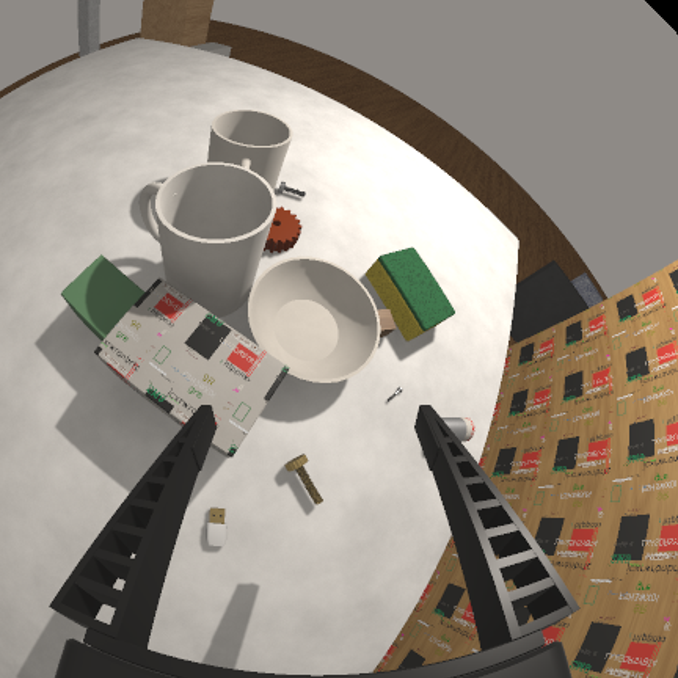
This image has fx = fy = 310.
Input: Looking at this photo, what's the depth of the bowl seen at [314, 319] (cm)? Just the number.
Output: 29.5
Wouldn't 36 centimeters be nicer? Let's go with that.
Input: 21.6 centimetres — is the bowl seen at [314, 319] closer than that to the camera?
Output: no
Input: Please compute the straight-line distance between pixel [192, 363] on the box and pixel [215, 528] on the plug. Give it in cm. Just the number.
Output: 12.8
